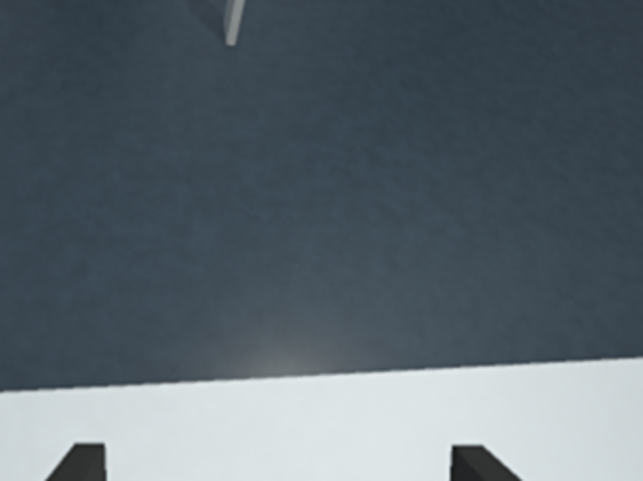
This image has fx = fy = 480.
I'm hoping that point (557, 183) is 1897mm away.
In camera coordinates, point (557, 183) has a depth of 2158mm.
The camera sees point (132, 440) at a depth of 388mm.
